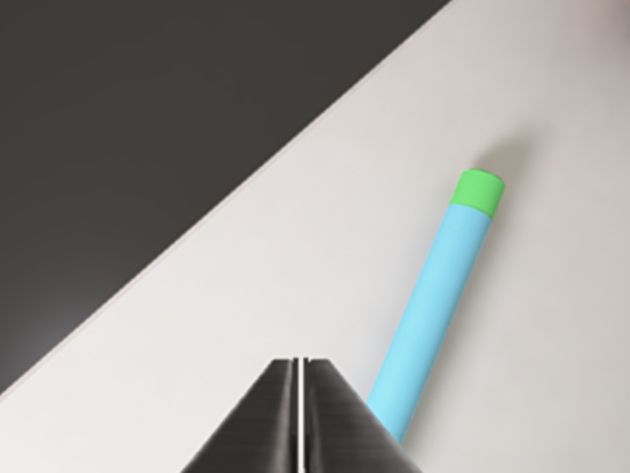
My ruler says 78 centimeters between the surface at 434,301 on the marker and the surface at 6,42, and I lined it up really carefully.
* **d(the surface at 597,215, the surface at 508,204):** 3.1 centimeters
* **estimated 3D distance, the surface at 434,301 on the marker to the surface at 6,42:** 78 centimeters
